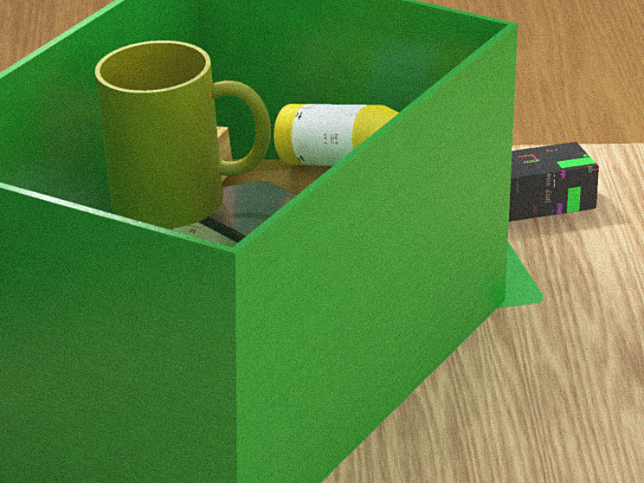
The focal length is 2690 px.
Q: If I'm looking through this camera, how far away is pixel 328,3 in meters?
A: roughly 1.92 m
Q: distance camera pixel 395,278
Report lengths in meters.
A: roughly 1.77 m
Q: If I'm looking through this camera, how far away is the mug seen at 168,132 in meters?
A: roughly 1.78 m
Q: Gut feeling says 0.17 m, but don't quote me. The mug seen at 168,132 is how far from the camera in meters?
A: roughly 1.78 m
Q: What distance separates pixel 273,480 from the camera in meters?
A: roughly 1.68 m
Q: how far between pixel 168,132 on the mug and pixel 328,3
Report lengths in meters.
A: roughly 0.2 m
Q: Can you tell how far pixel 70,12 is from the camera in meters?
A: roughly 4.31 m
